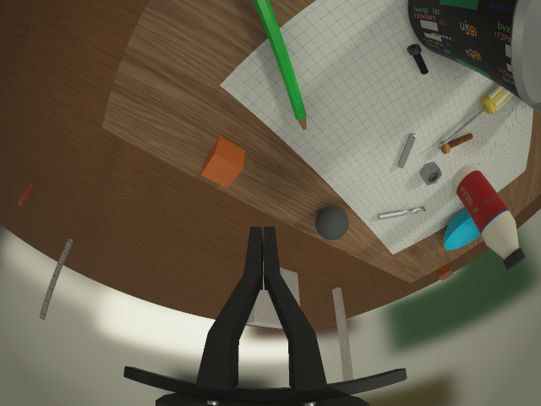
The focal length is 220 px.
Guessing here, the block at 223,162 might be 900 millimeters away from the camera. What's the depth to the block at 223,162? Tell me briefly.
Approximately 185 millimeters.
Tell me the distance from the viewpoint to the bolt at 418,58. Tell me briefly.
I'd say 125 millimeters.
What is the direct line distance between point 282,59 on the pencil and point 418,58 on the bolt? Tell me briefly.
Looks like 116 millimeters.
